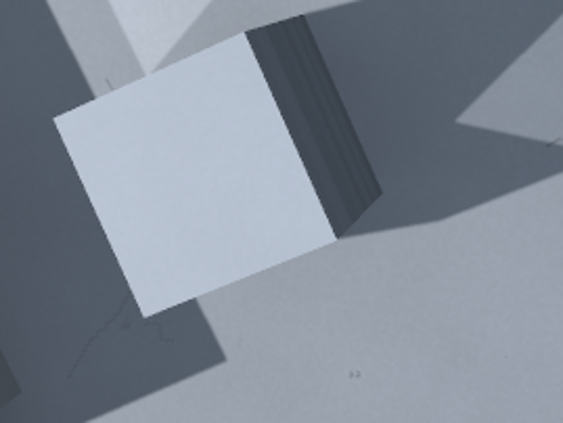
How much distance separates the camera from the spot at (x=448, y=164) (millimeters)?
Roughly 178 mm.
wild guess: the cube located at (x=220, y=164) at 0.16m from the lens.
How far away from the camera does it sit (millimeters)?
Roughly 158 mm.
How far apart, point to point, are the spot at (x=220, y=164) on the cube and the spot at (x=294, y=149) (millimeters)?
Roughly 9 mm.
